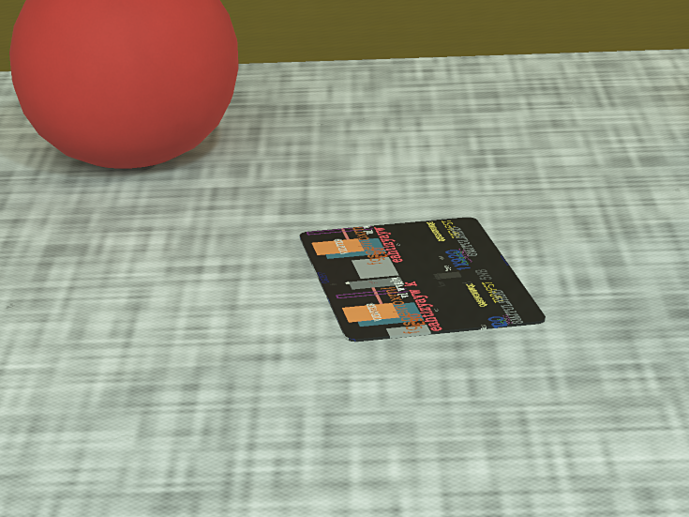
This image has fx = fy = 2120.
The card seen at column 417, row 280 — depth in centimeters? 59.2 centimeters from the camera.
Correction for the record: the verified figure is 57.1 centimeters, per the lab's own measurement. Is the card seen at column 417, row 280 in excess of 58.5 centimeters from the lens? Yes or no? No.
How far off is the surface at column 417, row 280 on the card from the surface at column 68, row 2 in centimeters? 15 centimeters
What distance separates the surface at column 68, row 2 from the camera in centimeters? Depth: 64.2 centimeters.
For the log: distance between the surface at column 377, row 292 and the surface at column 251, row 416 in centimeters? I get 8.1 centimeters.
